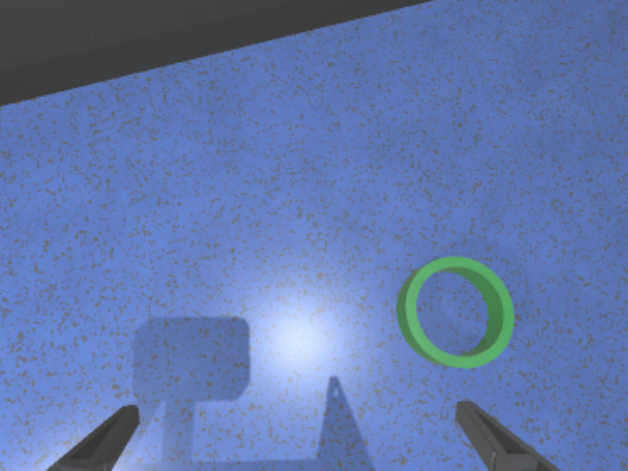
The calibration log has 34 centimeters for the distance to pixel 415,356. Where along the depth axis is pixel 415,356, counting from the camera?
34 centimeters
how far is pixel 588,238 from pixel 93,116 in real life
49.5 centimeters
